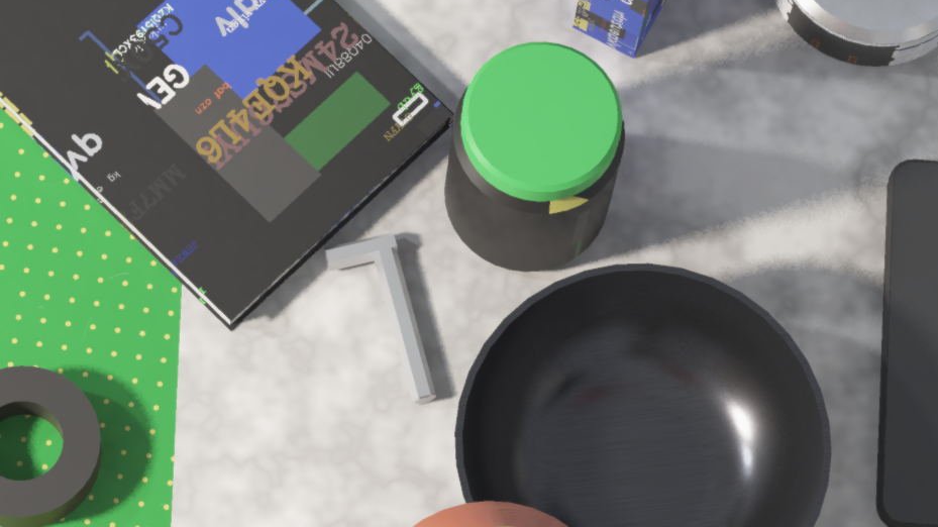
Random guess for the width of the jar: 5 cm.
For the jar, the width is 7 cm.
